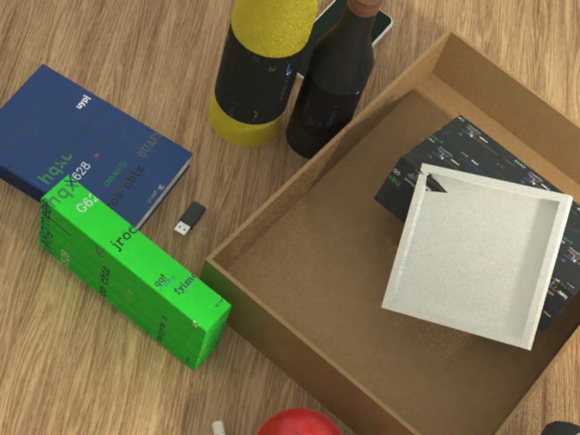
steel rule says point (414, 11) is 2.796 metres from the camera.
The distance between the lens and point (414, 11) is 2.796 metres.
